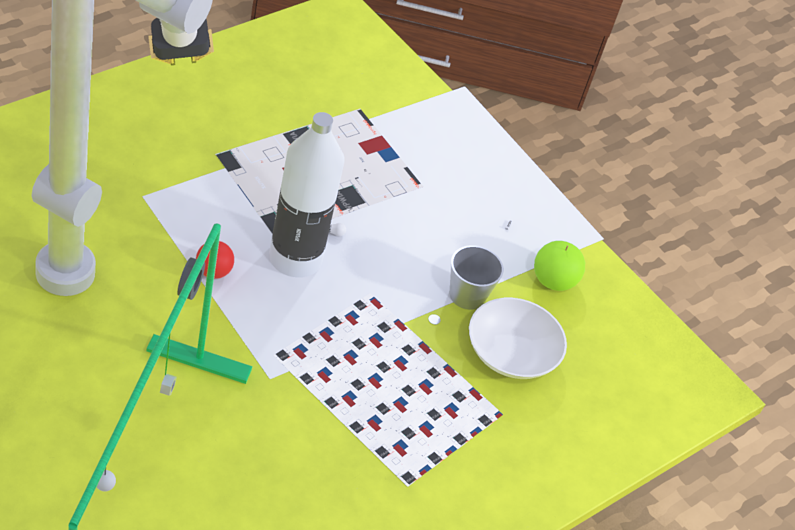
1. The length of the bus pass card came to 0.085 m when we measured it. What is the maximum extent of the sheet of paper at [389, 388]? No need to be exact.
around 0.3 m
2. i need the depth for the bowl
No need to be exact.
2.4 m.
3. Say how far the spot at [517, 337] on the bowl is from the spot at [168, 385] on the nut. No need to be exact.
The distance is about 0.6 m.
